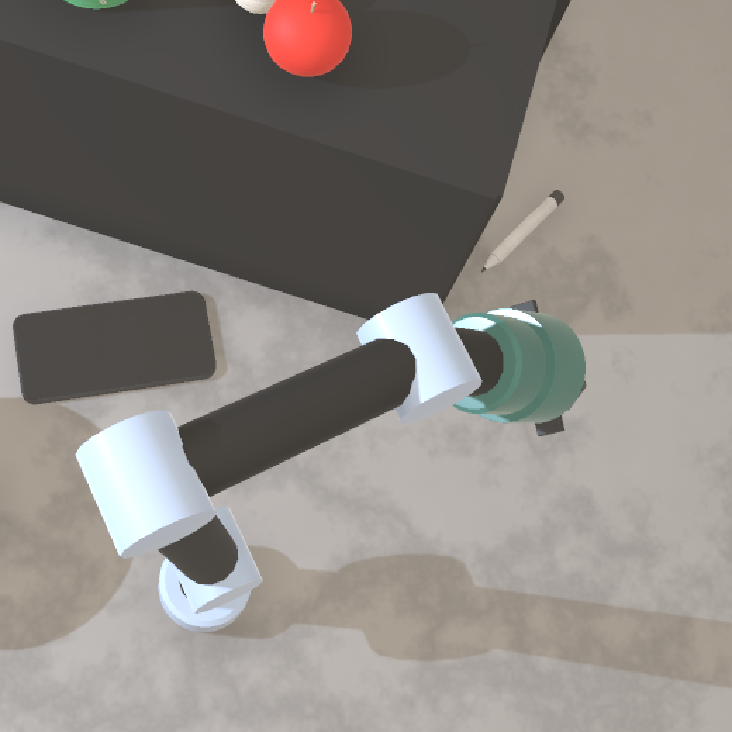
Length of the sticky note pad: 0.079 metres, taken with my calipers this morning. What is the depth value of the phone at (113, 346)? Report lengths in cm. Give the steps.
Physical span: about 15.9 cm
Opposite edges: (18, 360), (210, 332)
Apparent span = sqrt((210 - 18)^2 + (360 - 332)^2) = 194 px
Focal length: about 1590 px
Depth = focal length * physical span / apparent span = 1590 * 15.9 / 194 = 130.3 cm
